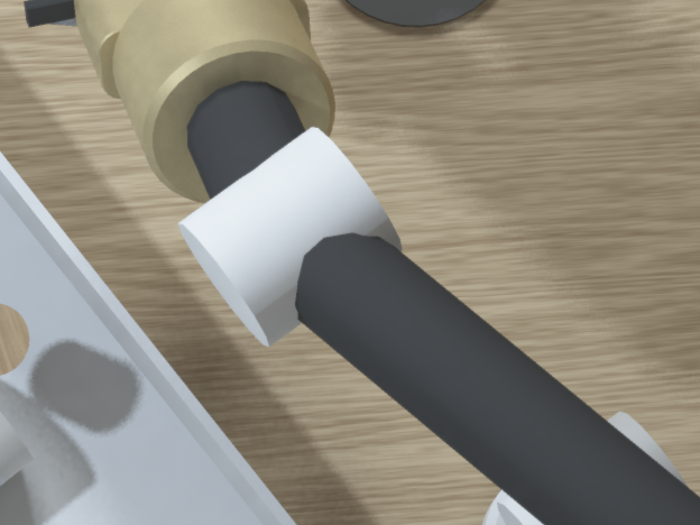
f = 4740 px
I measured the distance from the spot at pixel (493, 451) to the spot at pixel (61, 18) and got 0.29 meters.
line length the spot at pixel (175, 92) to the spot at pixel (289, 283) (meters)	0.1
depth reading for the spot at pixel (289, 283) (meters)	1.69
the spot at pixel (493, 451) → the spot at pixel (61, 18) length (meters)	0.29
